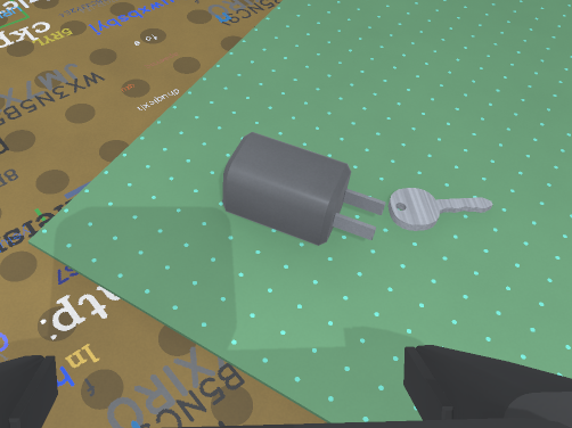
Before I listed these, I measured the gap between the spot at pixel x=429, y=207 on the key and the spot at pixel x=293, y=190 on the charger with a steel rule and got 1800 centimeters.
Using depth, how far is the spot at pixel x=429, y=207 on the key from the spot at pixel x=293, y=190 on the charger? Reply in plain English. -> That 1800 centimeters doesn't fit this picture. I'd estimate 6.2 centimeters.
